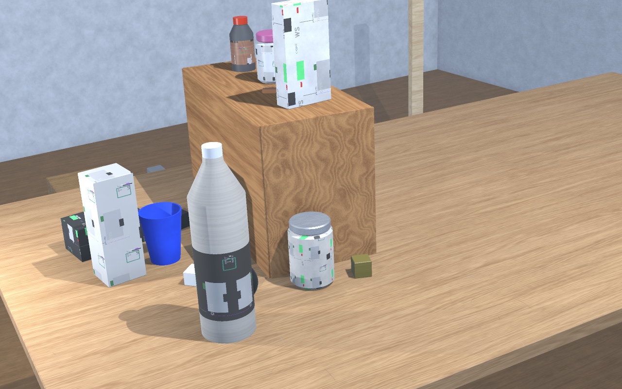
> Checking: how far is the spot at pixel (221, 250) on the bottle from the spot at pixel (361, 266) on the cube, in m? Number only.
0.32
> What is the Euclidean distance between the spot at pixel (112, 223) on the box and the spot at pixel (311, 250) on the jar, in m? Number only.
0.35
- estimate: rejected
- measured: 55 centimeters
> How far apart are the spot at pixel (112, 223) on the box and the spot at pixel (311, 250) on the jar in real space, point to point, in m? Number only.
0.55
